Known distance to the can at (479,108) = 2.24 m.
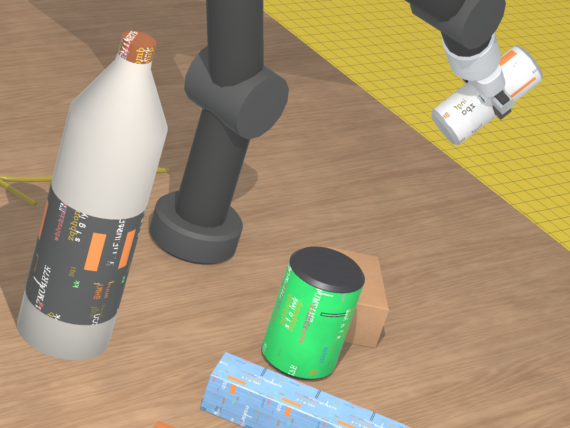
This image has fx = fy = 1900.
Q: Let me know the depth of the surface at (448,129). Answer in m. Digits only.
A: 2.24
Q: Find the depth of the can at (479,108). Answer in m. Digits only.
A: 2.24
